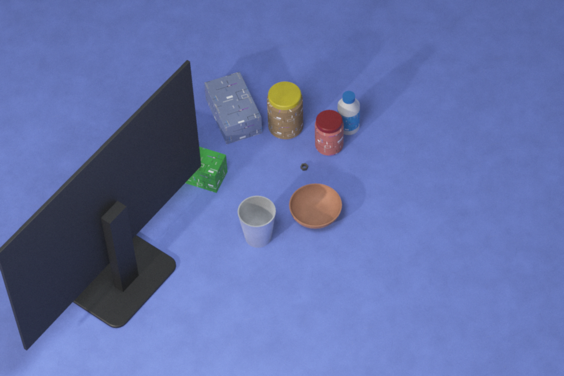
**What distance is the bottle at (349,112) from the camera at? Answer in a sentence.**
I'd estimate 3.86 m.

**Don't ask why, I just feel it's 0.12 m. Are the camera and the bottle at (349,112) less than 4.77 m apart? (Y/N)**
Y.

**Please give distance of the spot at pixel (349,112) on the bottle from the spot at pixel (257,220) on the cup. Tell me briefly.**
Approximately 0.35 m.

